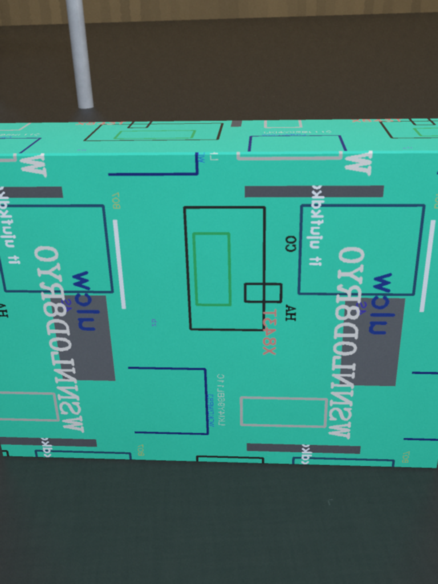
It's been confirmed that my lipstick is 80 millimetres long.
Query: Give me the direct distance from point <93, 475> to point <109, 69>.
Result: 1511 millimetres.
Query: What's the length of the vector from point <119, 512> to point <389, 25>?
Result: 2738 millimetres.
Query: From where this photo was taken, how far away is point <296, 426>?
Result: 312 millimetres.
